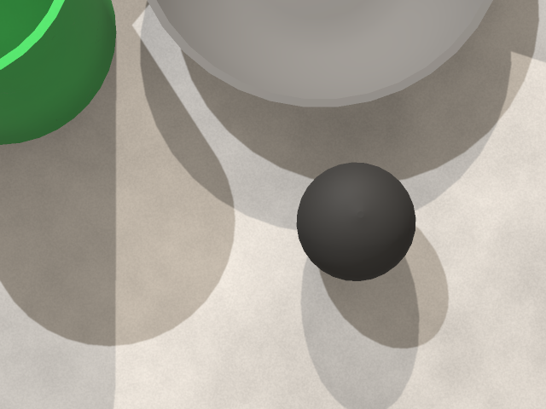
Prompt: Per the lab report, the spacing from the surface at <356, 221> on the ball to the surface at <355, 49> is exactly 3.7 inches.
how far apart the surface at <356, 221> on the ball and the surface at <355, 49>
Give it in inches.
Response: 3.7 inches

